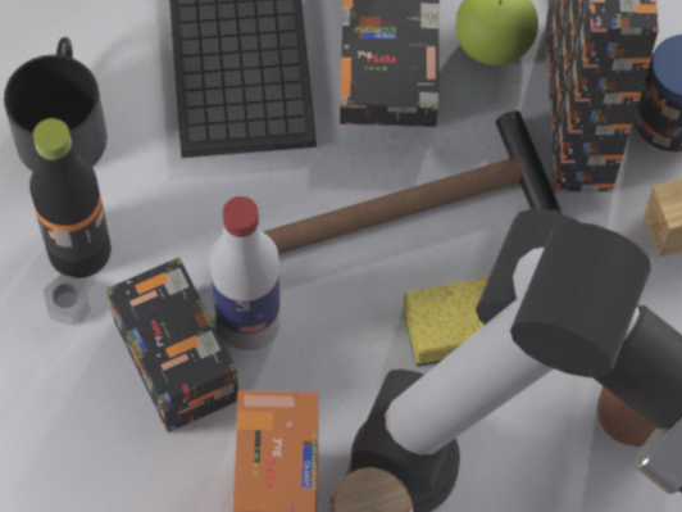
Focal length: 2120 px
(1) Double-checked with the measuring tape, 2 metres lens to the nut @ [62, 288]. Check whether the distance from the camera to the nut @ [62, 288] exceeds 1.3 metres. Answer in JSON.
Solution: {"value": true}
